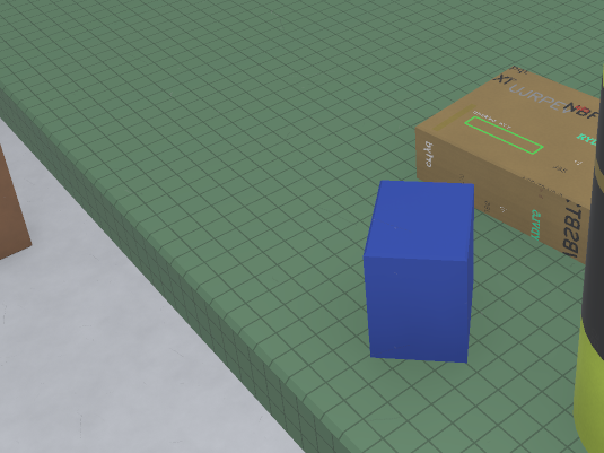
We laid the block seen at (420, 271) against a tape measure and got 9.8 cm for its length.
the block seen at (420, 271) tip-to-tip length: 9.8 cm
